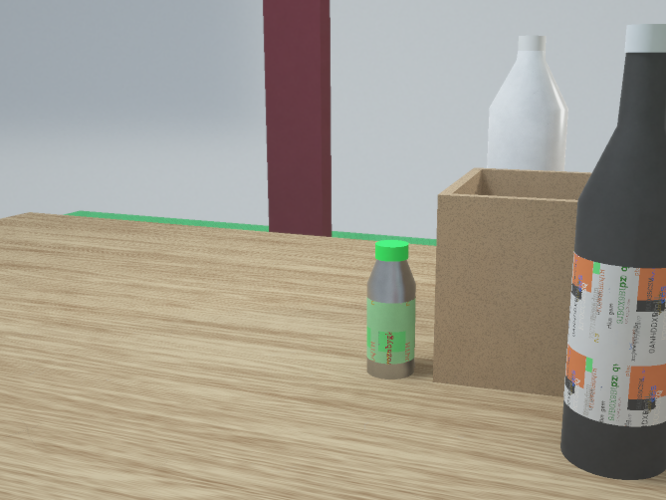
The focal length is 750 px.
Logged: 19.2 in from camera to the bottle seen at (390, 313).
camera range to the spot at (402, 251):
19.1 in
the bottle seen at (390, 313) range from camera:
19.2 in
